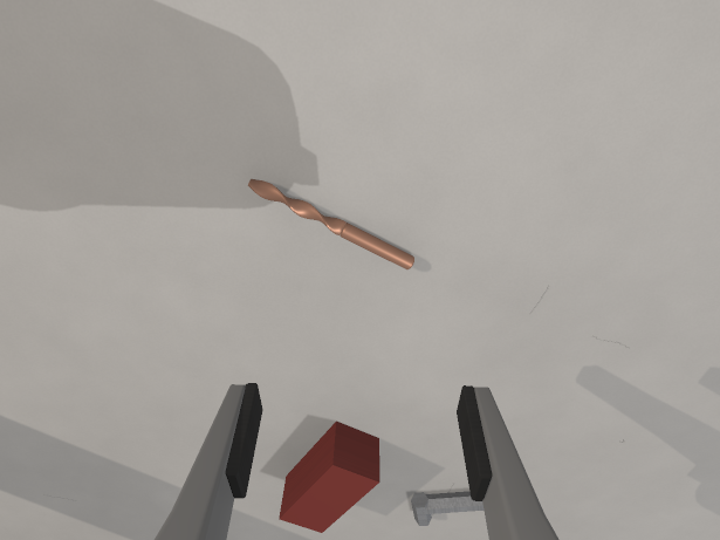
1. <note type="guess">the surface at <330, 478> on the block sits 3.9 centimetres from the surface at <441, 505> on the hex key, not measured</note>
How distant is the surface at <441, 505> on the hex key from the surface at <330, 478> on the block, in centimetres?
7.8 centimetres.
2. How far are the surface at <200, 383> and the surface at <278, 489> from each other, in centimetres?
8.9 centimetres.
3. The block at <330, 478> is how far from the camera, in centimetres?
21.7 centimetres.
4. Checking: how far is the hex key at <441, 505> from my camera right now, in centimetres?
25.7 centimetres.
